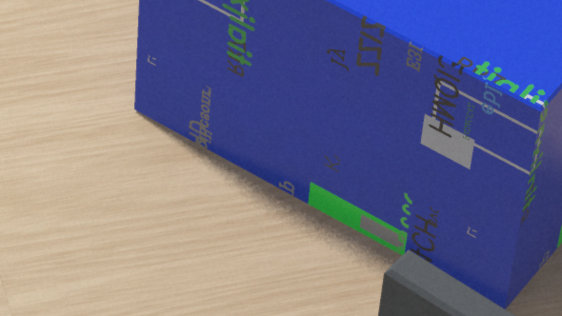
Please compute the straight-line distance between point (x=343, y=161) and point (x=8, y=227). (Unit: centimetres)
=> 9.6 cm.
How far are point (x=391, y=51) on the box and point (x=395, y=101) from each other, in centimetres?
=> 1.7 cm.
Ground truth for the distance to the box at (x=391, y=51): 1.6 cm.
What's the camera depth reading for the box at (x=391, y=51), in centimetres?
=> That 1.6 cm doesn't fit this picture. I'd estimate 82.4 cm.
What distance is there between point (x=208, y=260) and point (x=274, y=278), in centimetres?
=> 2 cm.
